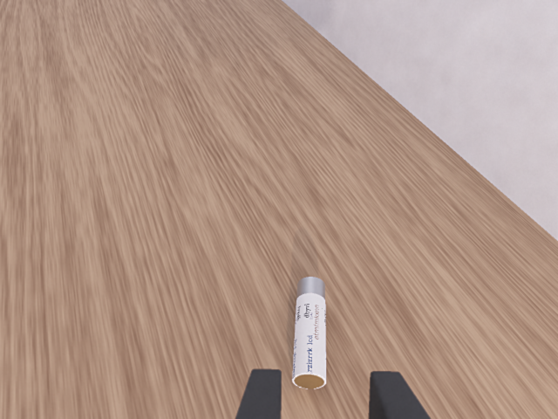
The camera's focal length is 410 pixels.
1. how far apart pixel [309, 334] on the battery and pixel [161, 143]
22.6 cm
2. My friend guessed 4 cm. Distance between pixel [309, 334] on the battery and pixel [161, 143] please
22.6 cm
